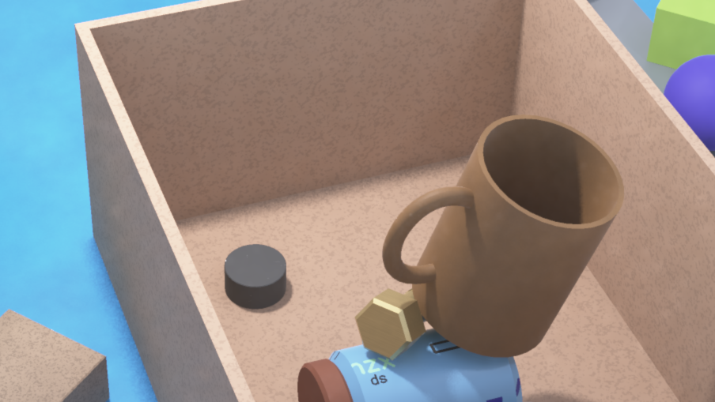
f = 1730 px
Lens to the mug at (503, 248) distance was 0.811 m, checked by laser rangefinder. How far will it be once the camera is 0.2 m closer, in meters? 0.611 m
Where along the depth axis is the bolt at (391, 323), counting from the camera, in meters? 0.85 m
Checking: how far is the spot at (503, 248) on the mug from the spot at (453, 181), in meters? 0.275 m
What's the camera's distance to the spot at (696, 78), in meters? 1.084 m
